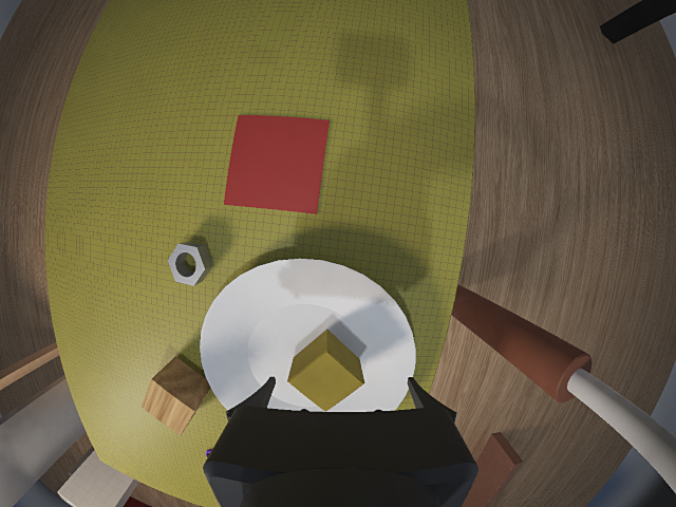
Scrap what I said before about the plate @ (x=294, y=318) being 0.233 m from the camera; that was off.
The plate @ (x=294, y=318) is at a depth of 0.262 m.
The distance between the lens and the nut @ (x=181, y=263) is 0.246 m.
